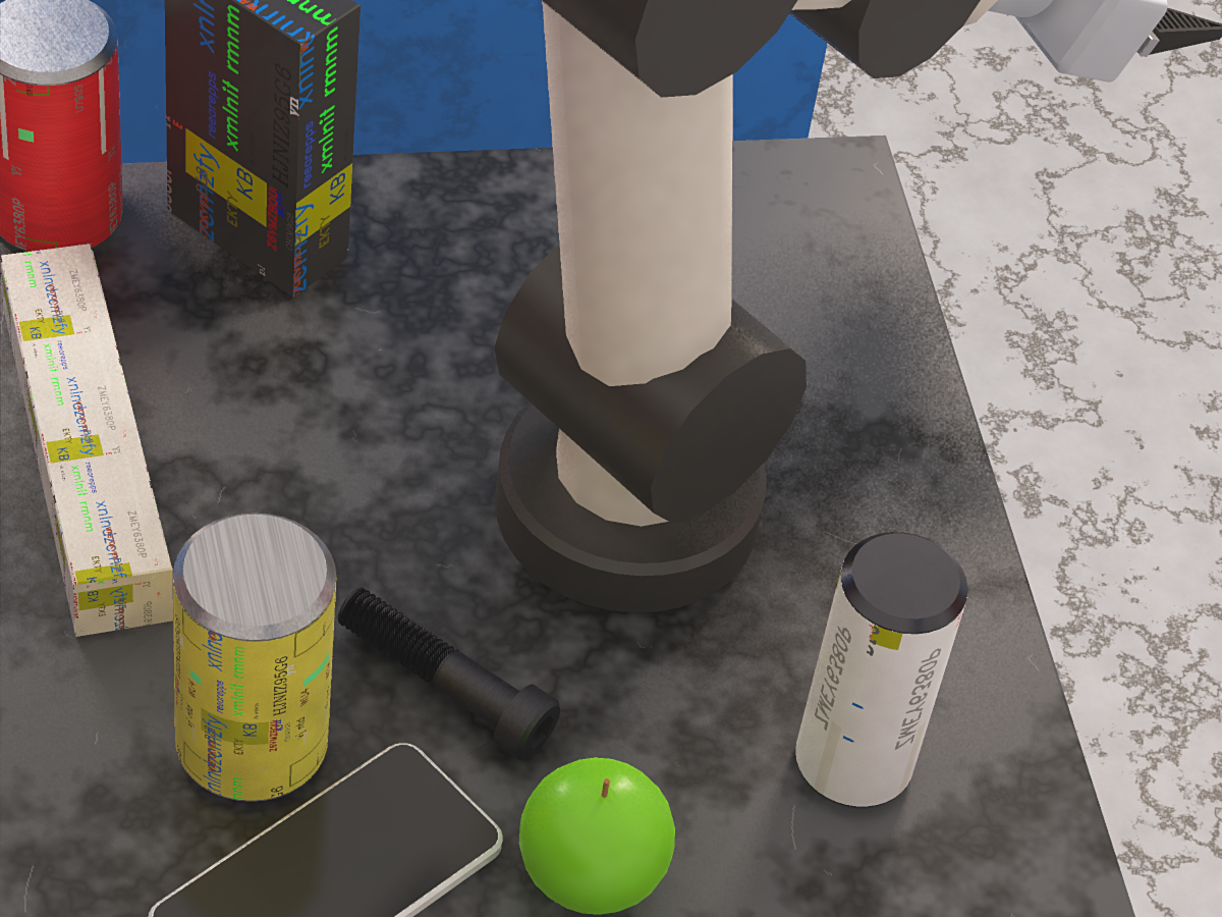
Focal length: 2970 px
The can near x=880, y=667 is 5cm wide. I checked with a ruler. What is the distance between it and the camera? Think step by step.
Actual size = 5.0 cm (given)
Endpoints: (820, 651), (938, 688)
Apparent size = sqrt((938 - 820)^2 + (688 - 651)^2) = 124 px
Depth = focal length * actual size / apparent size = 2970 * 5.0 / 124 = 119.8 cm
